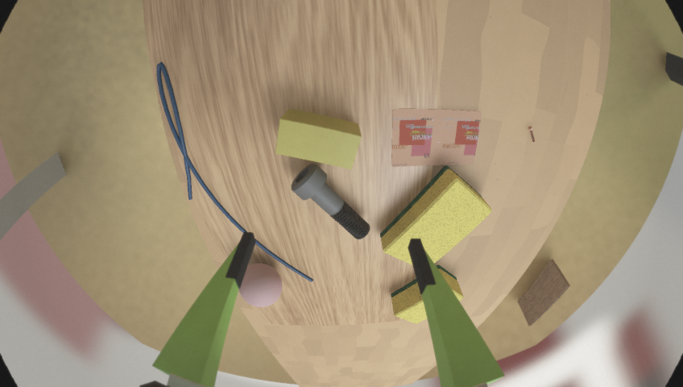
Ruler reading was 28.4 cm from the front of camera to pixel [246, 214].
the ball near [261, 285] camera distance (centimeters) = 28.6
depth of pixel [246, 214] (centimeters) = 28.4
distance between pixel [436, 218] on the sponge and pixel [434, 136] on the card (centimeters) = 8.9
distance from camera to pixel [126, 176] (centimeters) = 104
